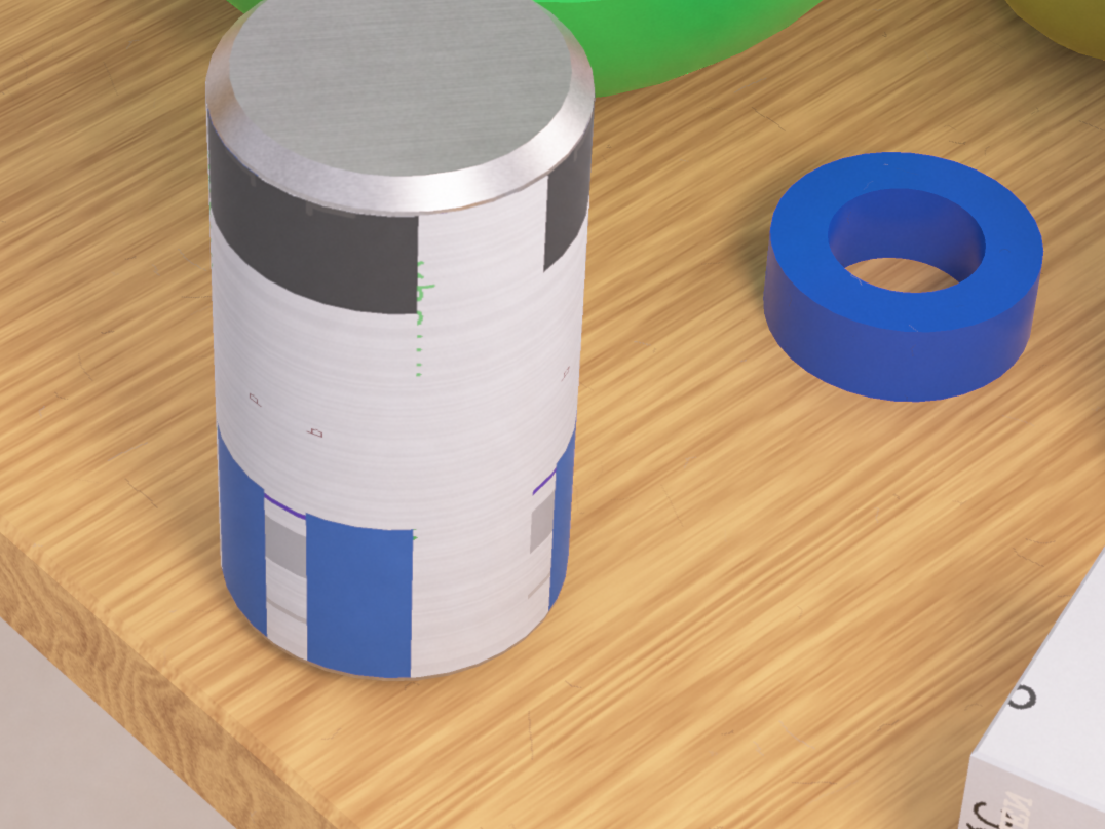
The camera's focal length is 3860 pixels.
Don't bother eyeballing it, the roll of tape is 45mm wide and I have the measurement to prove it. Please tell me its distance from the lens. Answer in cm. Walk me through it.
Real size = 4.5 cm (from the question)
Edges: (767, 257), (1036, 296)
Apparent size = √((1036 - 767)² + (296 - 257)²) = 272 px
Depth = focal length · real size / apparent size = 3860 · 4.5 / 272 = 63.9 cm
